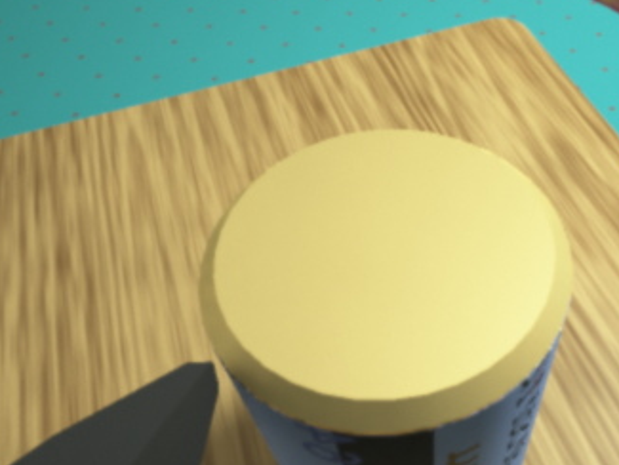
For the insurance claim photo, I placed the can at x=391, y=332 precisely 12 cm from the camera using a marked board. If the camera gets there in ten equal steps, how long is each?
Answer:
1.2 cm
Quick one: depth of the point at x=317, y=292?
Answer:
~12.9 cm
